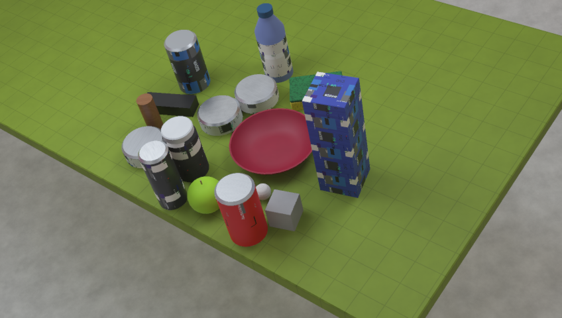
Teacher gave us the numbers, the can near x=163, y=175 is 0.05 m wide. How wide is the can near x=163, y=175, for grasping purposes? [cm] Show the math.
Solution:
Physical size = 5.0 cm (your figure)
Answer: 5.0 cm
